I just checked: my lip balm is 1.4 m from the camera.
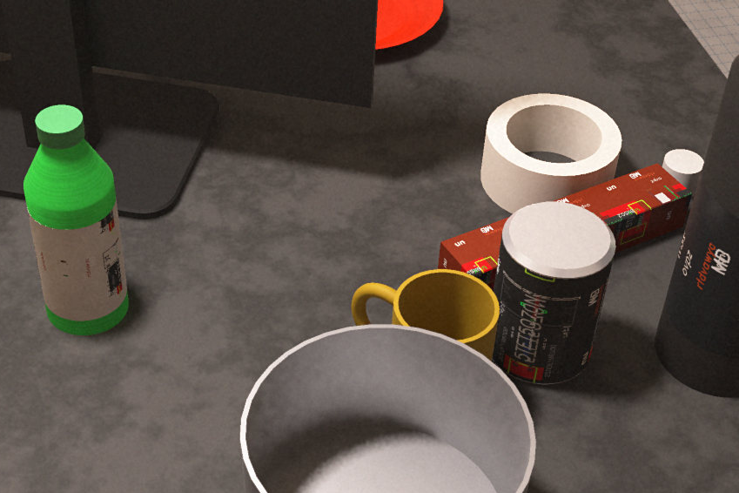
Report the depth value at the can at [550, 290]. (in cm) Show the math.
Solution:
True size ≈ 7.2 cm
Opposite edges: (494, 282), (602, 303)
Size in the image = sqrt((602 - 494)^2 + (303 - 282)^2) = 110 px
Focal length ≈ 1300 px
Distance from the camera = focal length * true size / size in the image = 1300 * 7.2 / 110 = 85.1 cm
